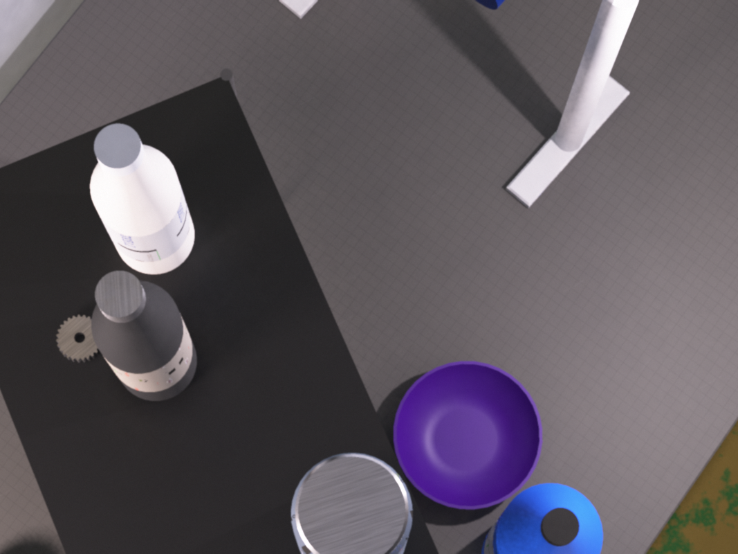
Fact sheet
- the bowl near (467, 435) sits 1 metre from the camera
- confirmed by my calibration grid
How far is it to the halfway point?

0.5 metres.

